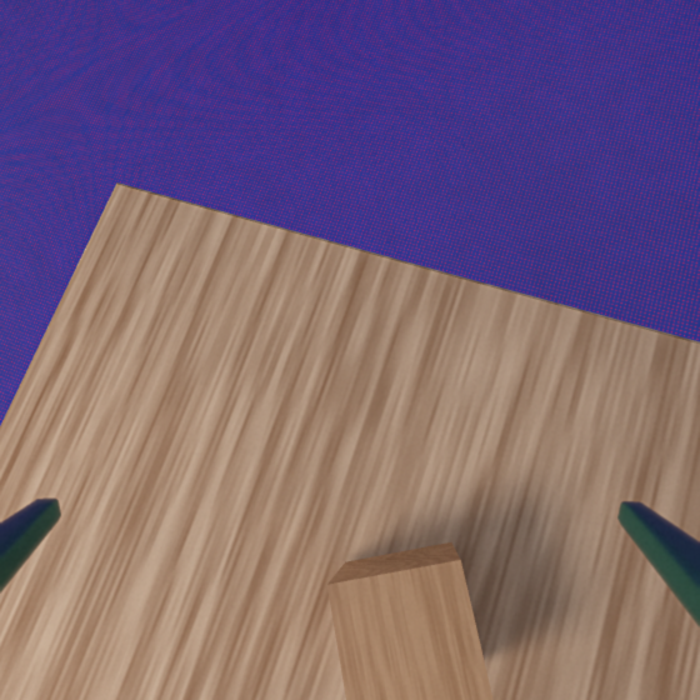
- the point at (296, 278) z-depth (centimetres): 26.7
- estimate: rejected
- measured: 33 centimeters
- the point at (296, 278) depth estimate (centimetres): 33
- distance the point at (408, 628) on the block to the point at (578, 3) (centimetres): 194.4
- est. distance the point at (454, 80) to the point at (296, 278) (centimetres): 151.6
